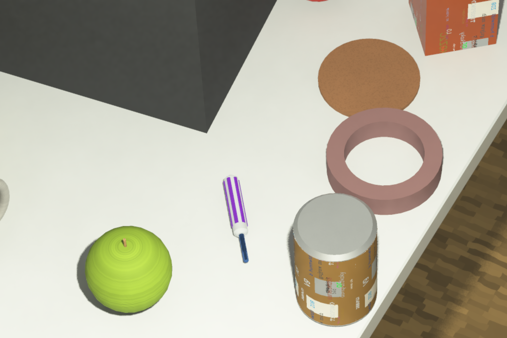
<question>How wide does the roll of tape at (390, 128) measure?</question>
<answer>The span of the roll of tape at (390, 128) from edge to edge is 0.11 meters.</answer>
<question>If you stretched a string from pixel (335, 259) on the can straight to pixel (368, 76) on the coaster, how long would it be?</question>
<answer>The direct distance between pixel (335, 259) on the can and pixel (368, 76) on the coaster works out to 0.31 meters.</answer>
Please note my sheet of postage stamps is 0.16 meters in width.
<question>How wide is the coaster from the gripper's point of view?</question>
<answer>Measured across, the coaster comes to 0.1 meters.</answer>
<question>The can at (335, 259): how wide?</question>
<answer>For the can at (335, 259), the width is 0.07 meters.</answer>
